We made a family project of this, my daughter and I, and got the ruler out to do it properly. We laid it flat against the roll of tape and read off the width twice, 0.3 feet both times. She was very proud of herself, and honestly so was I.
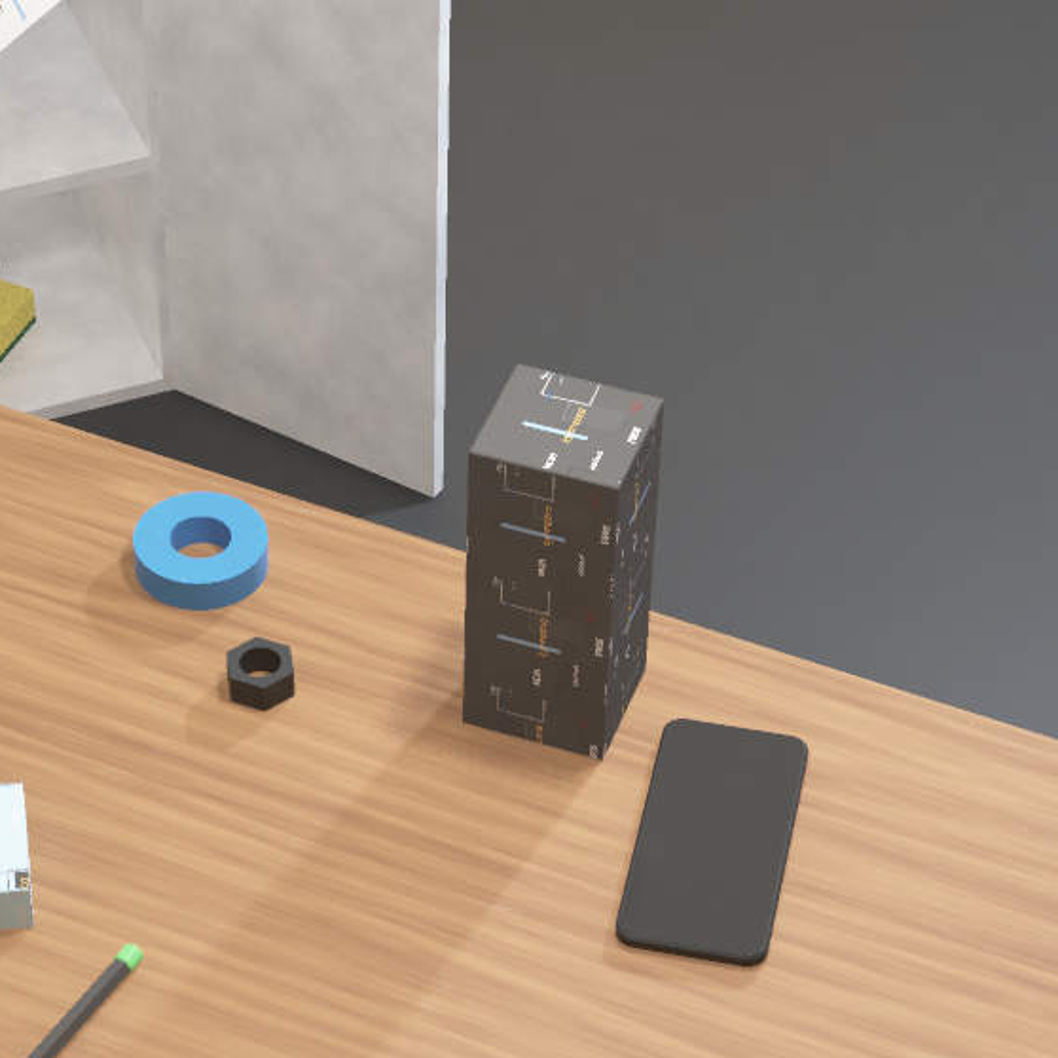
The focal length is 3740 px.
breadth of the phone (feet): 0.3
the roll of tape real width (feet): 0.3
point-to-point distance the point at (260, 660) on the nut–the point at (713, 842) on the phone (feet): 1.1
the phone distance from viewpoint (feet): 8
